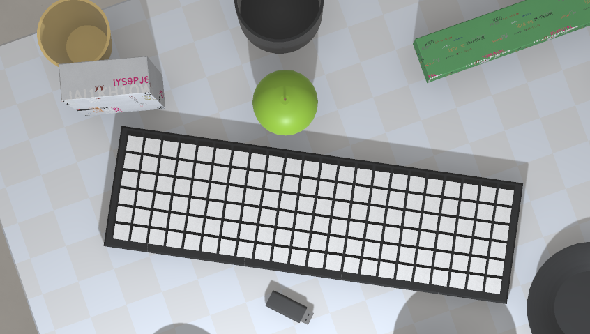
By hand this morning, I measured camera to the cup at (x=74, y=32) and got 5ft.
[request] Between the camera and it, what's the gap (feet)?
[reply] 5
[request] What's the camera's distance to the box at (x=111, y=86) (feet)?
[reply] 4
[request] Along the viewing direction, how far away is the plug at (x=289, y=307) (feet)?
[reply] 5
